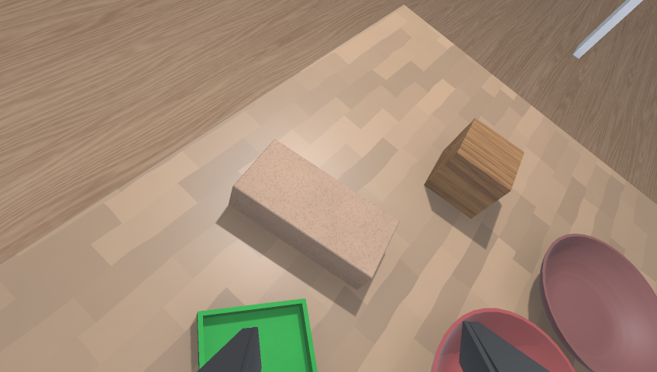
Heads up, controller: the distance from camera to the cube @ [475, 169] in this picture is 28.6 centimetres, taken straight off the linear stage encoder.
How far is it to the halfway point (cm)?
14.3 centimetres.

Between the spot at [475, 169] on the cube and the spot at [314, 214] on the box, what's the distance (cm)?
12.5 centimetres.

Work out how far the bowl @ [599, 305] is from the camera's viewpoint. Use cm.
31.4 centimetres.

